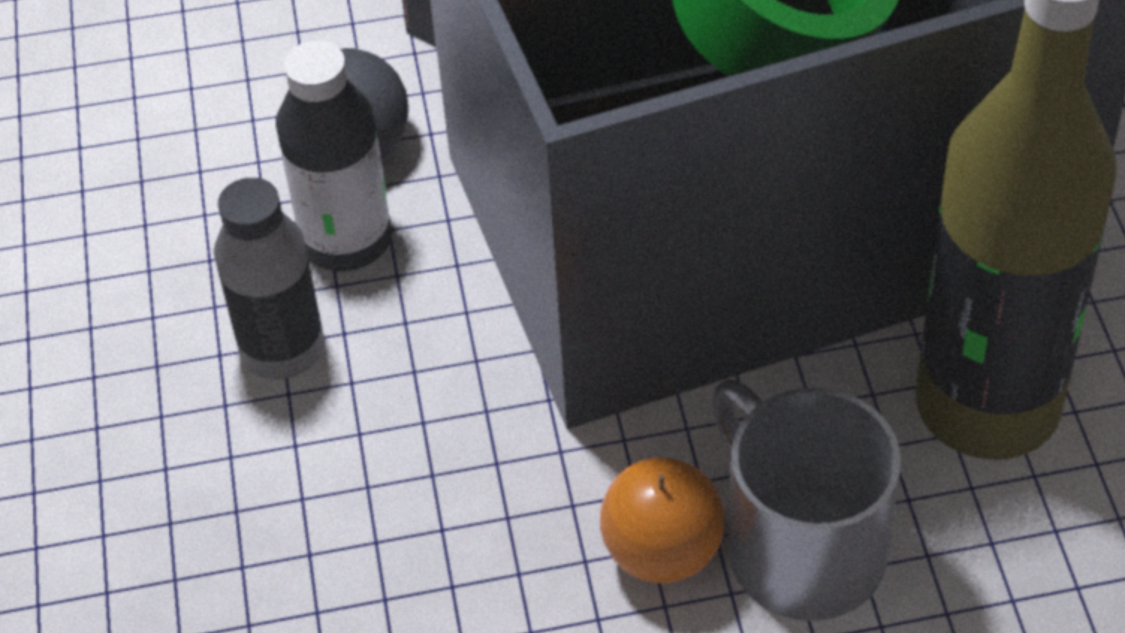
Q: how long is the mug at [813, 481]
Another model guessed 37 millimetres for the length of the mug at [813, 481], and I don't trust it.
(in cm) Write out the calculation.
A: Distance ≈ 105.0 cm
Endpoints: (807, 388), (807, 620)
Size in pixels = 620 − 388 = 232 px
Focal length ≈ 2210 px
Actual size = distance × size in pixels ÷ focal length = 105.0 × 232 ÷ 2210 = 11.0 cm
